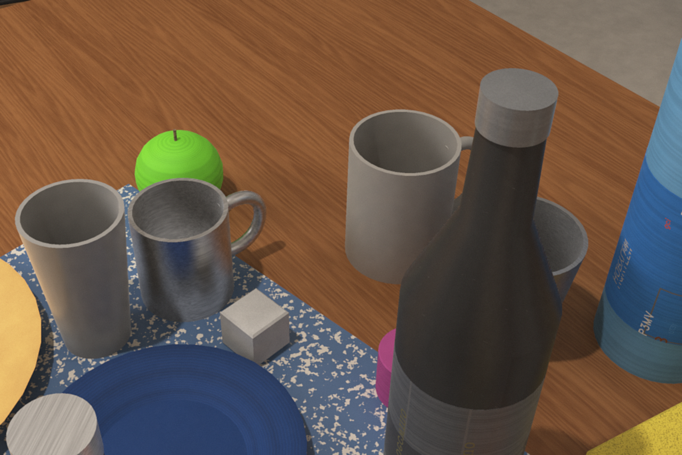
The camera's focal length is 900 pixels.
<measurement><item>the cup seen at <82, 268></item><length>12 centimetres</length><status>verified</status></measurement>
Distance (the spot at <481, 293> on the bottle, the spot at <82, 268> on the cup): 27 centimetres
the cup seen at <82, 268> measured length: 12 centimetres
